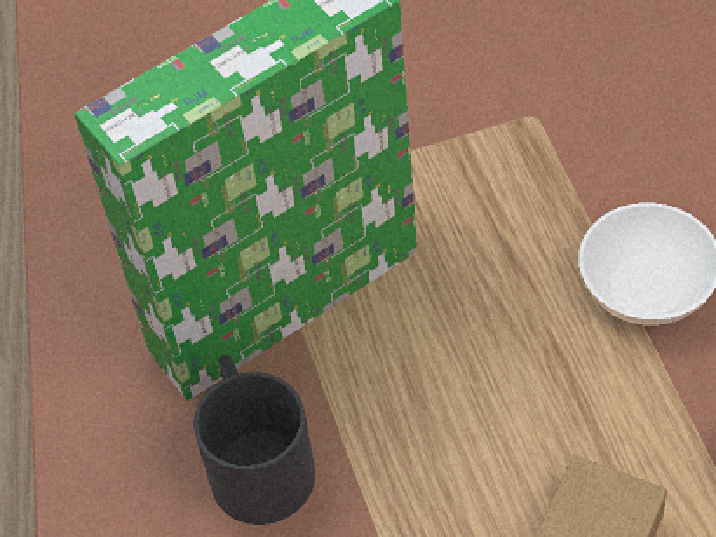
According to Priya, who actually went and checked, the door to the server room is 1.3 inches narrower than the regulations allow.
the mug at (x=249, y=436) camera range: 50.6 inches
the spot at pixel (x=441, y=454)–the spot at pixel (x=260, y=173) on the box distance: 9.9 inches
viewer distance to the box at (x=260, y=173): 46.2 inches
